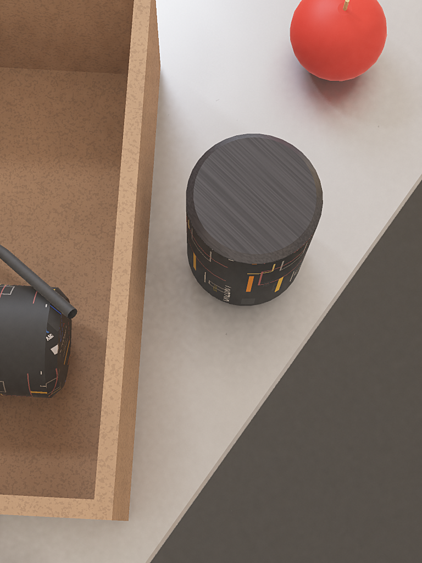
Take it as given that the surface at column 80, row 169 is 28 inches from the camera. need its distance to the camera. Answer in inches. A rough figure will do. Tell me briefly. 28 inches.
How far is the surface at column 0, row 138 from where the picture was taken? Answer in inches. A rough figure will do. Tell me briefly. 28 inches from the camera.
